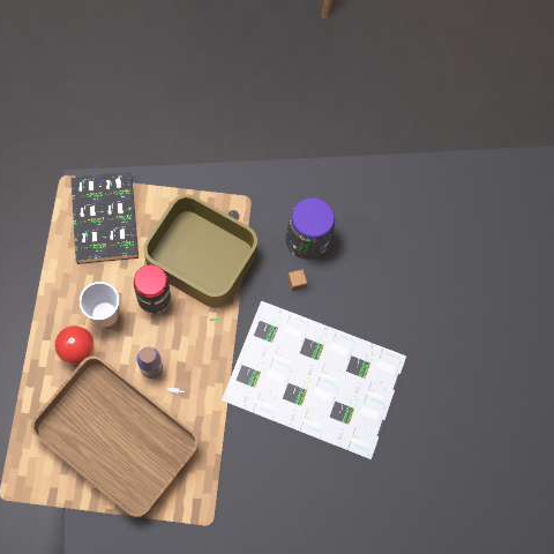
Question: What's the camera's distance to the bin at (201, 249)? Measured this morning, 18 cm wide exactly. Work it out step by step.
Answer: Real size ≈ 18.0 cm, as given
Endpoints: (157, 224), (244, 276)
Apparent size = √((244 − 157)² + (276 − 224)²) = 101 px
Focal length ≈ 900 px
Distance = focal length × real size ÷ apparent size = 900 × 18.0 ÷ 101 = 160.4 cm
